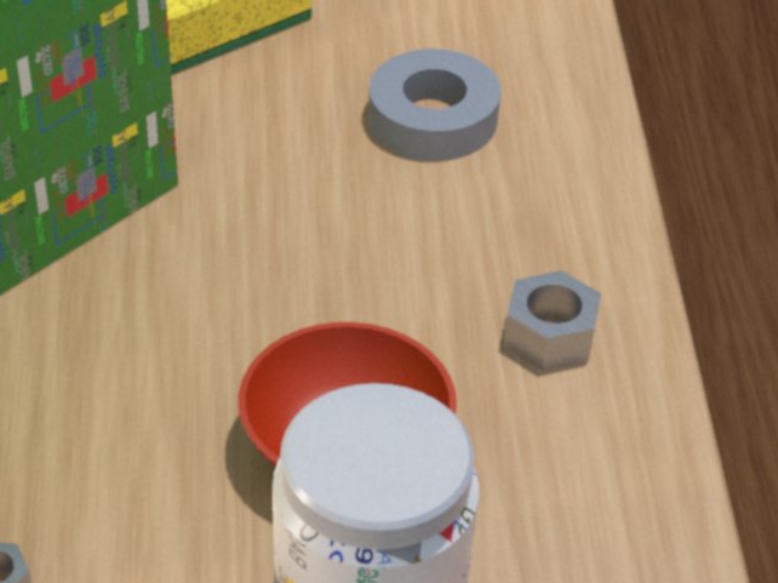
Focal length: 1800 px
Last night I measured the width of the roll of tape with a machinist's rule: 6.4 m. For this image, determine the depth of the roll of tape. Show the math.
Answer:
6.4 m can't be right, so I'll go by the picture.
Real span ≈ 6.4 cm
Endpoints: (369, 104), (498, 104)
Apparent span = 498 − 369 = 129 px
Distance from the camera = focal length × real span / apparent span = 1800 × 6.4 / 129 = 89.3 cm
